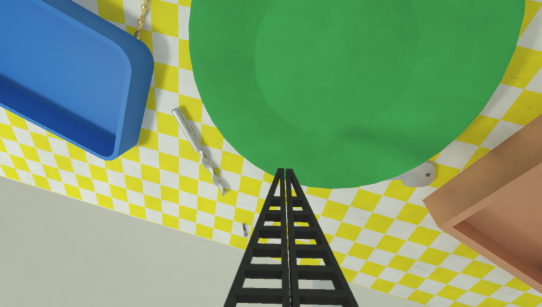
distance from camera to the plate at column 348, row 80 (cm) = 17
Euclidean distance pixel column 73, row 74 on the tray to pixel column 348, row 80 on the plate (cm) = 25
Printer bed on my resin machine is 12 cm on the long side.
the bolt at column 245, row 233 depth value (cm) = 28
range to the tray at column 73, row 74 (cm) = 22
